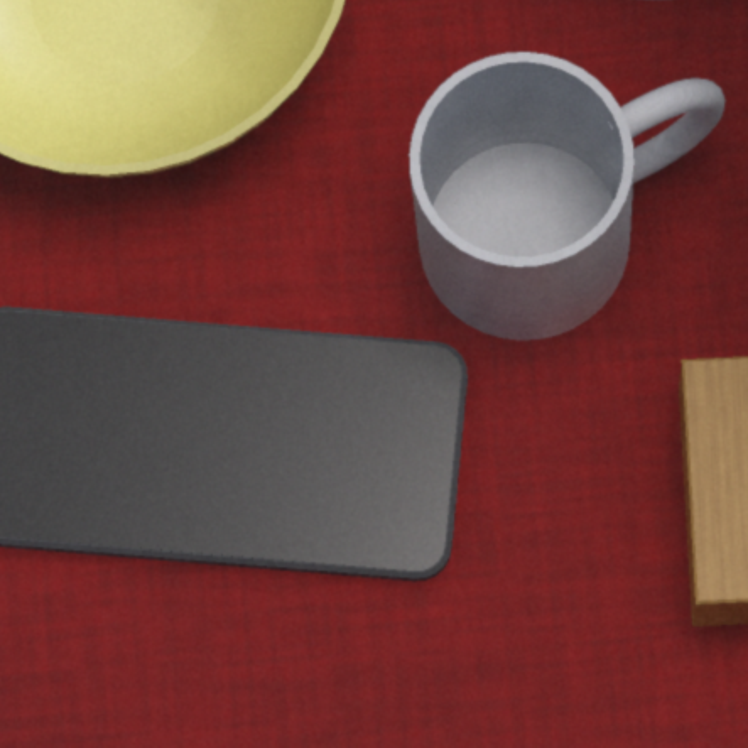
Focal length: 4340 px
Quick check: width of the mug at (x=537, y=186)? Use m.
0.07m.
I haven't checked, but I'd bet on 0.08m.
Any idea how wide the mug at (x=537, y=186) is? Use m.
0.07m.
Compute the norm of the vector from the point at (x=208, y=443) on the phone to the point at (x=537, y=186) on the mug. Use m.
0.14m.
